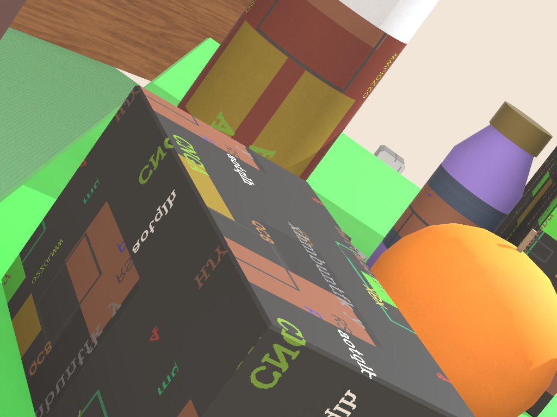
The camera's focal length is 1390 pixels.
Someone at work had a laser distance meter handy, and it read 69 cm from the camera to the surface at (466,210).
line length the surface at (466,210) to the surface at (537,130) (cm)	5
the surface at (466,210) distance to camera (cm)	69
